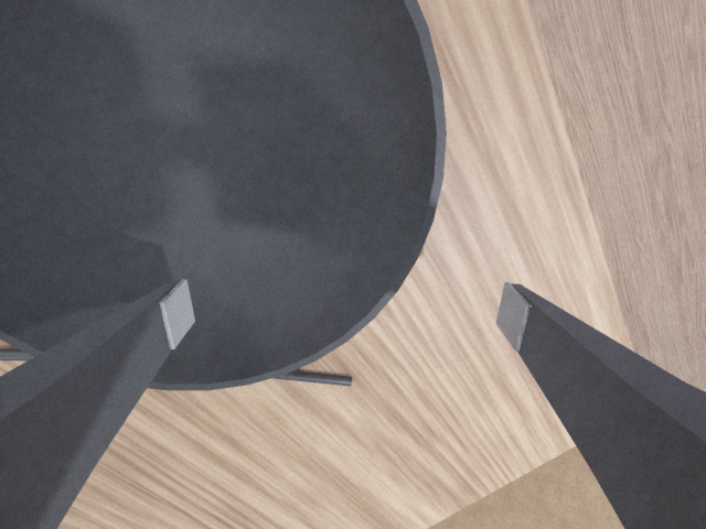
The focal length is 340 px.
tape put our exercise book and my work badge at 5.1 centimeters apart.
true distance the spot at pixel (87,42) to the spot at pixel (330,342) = 11.9 centimeters.
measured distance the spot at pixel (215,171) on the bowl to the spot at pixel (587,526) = 58.4 centimeters.
